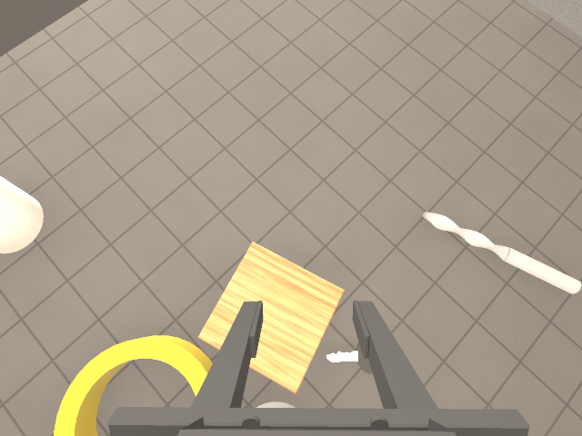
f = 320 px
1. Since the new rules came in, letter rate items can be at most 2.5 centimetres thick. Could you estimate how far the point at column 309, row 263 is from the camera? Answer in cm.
Maybe 25.3 centimetres.
